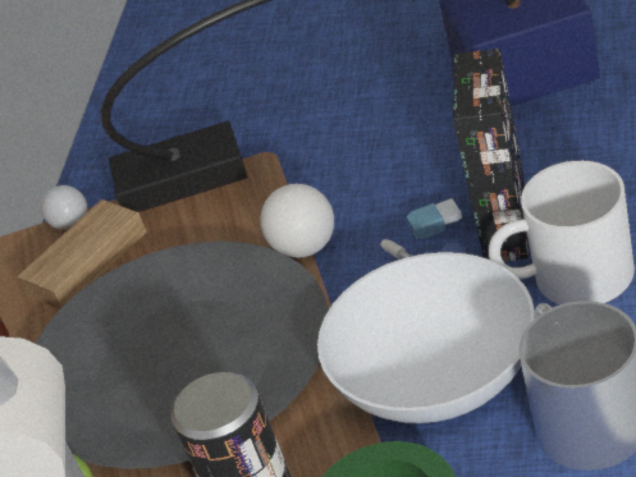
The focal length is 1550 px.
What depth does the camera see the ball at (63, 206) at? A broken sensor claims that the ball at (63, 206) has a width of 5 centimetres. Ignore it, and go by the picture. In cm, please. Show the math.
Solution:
Actual span: about 4.1 cm
Opposite edges: (47, 221), (78, 191)
Span in the image = sqrt((78 - 47)^2 + (221 - 191)^2) = 43 px
Depth = focal length * actual span / span in the image = 1550 * 4.1 / 43 = 147.8 cm
